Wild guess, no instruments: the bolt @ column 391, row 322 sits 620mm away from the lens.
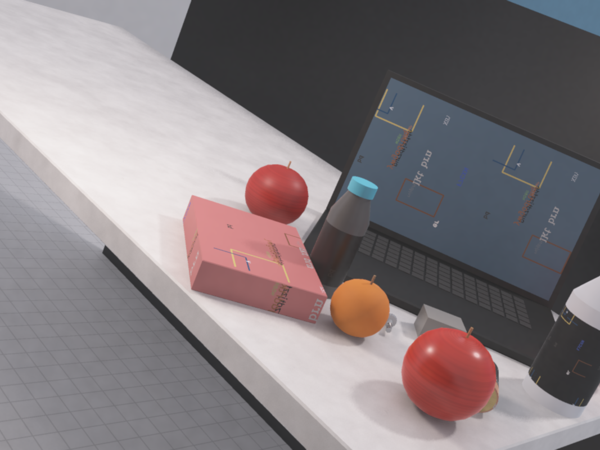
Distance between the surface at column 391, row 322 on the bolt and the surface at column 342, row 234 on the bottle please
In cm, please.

Around 10.8 centimeters

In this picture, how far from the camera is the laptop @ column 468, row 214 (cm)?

Around 114.5 centimeters

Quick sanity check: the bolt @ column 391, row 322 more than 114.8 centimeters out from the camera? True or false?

False

